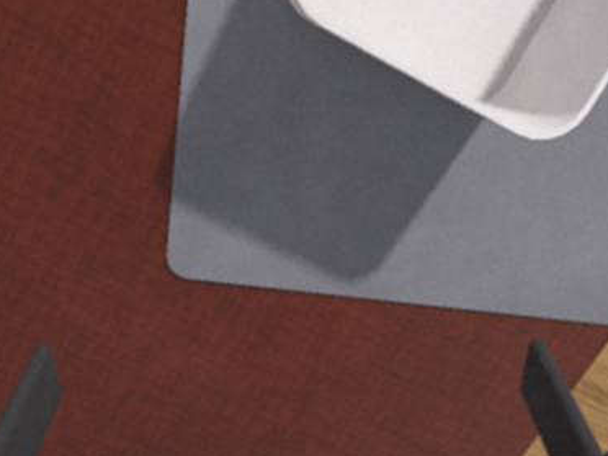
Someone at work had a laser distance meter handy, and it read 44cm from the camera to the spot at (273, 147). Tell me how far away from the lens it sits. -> 44cm
